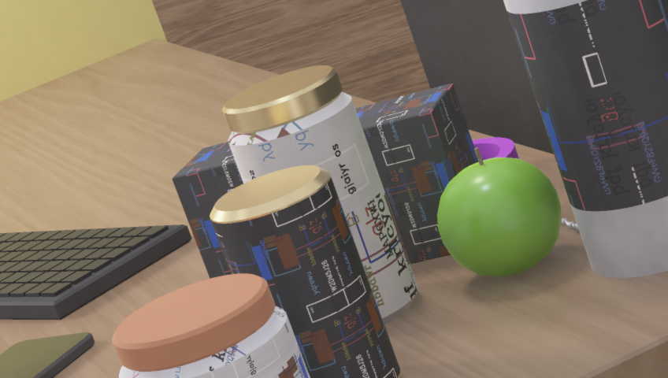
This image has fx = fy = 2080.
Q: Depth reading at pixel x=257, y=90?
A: about 119.3 cm
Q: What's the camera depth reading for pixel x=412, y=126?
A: about 124.9 cm
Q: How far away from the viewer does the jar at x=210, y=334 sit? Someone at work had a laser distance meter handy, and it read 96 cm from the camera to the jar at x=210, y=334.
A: 96 cm
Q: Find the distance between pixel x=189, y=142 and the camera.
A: about 182.7 cm
